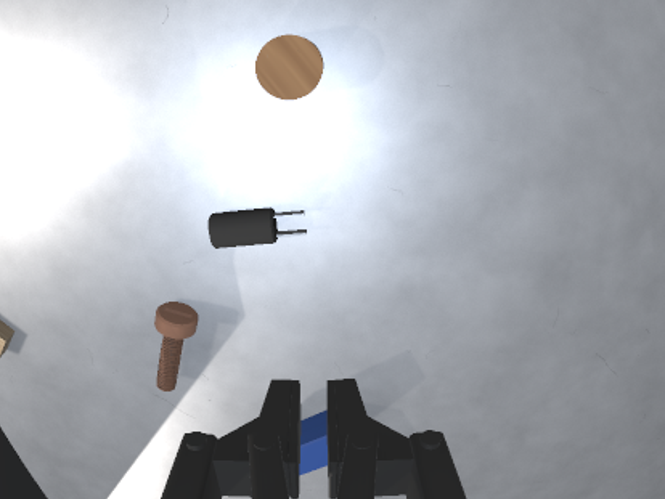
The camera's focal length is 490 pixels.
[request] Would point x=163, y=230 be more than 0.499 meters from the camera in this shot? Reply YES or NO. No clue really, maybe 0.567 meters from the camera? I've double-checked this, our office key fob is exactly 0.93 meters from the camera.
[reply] NO
